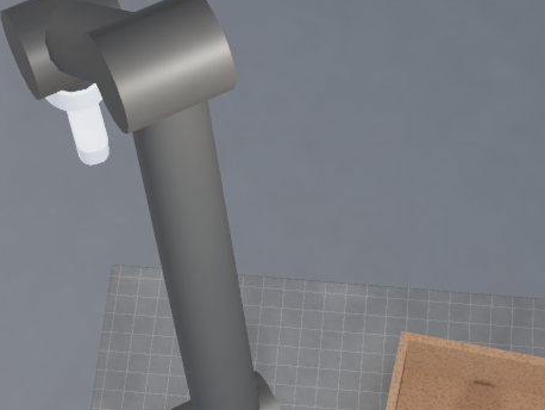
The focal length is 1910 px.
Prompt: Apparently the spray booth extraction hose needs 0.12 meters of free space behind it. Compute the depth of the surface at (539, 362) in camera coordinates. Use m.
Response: 1.93

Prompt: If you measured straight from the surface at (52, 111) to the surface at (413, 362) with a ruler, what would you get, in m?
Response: 1.08

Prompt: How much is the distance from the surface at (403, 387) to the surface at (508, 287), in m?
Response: 0.79

